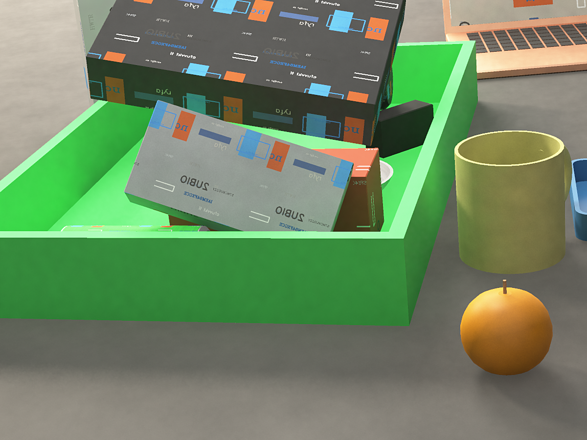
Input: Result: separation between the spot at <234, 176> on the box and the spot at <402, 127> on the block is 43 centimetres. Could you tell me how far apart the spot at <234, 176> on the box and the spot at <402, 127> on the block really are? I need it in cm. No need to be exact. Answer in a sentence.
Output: I get 43 centimetres.
